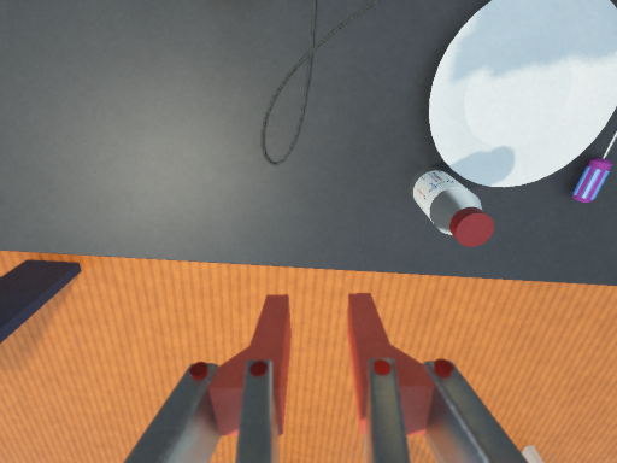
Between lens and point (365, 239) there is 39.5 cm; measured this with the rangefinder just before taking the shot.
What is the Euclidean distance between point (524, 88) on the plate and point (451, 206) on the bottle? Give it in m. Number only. 0.151
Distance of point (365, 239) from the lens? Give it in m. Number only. 0.395
